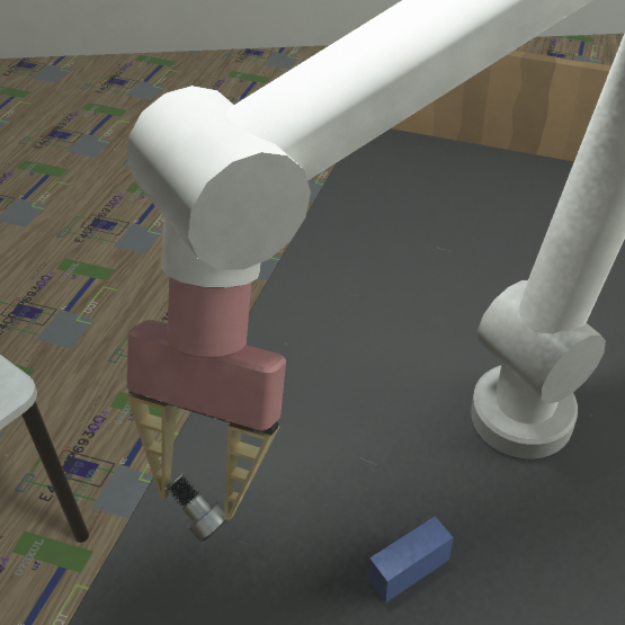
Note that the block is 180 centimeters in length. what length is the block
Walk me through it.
180 centimeters can't be right, so I'll go by the picture.
Depth ≈ 79.3 cm
Edges: (372, 584), (448, 532)
Size in the image = √((448 - 372)² + (584 - 532)²) = 92 px
Focal length ≈ 800 px
Actual size = depth · size in the image / focal length = 79.3 · 92 / 800 = 9.1 cm
